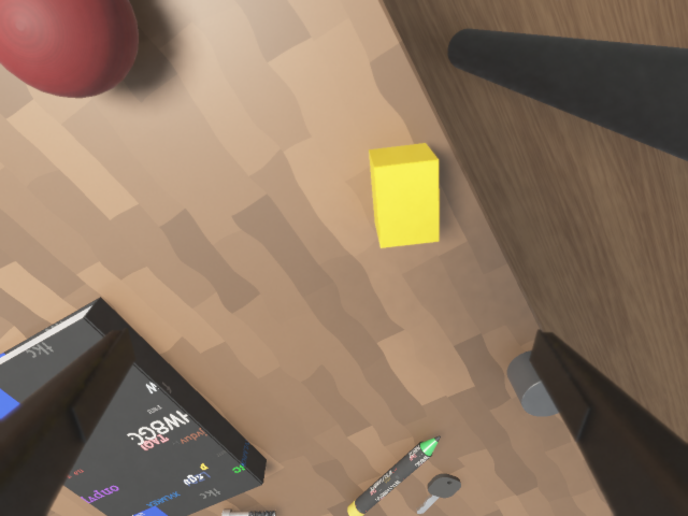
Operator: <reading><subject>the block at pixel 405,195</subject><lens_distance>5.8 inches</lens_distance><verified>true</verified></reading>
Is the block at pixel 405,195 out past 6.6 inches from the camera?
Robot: No.
